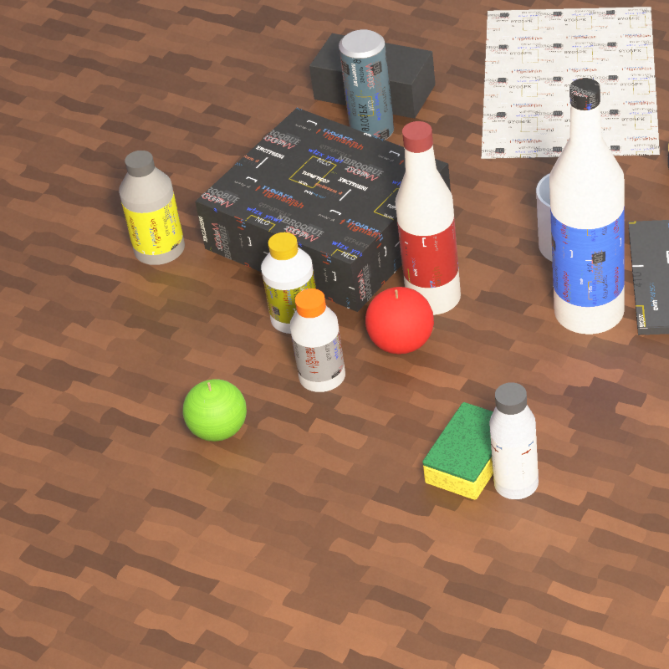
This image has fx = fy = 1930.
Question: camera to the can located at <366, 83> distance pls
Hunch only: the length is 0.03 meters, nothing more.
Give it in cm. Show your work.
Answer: Real span ~ 12.6 cm
Endpoints: (360, 30), (371, 134)
Apparent span = sqrt((371 - 360)**2 + (134 - 30)**2) = 105 px
Distance from the camera = focal length * real span / apparent span = 1930 * 12.6 / 105 = 231.6 cm
